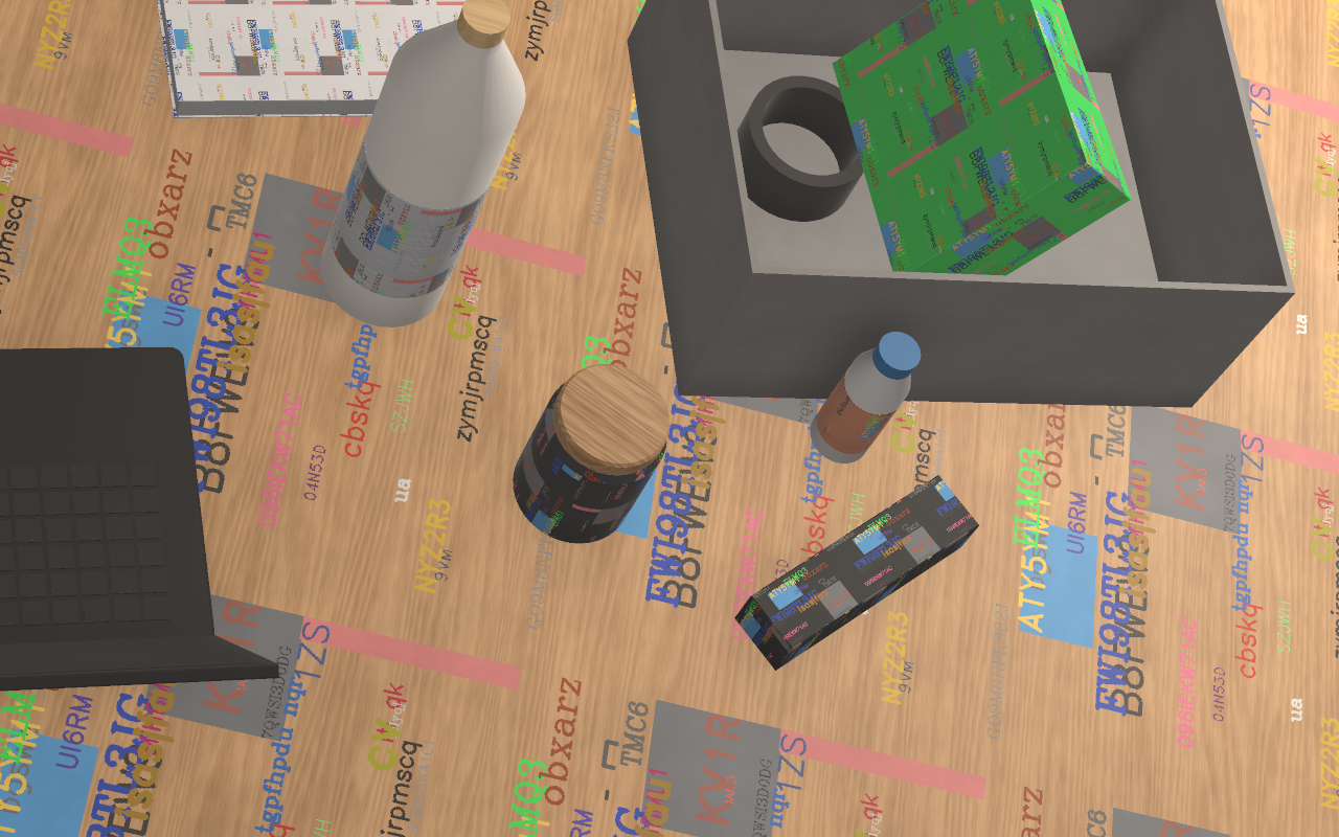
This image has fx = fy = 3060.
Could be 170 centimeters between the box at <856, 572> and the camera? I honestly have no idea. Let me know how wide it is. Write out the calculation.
Depth ≈ 207.2 cm
Opposite edges: (836, 541), (877, 602)
Size in the image = sqrt((877 - 836)^2 + (602 - 541)^2) = 73 px
Physical size = depth * size in the image / focal length = 207.2 * 73 / 3060 = 4.9 cm
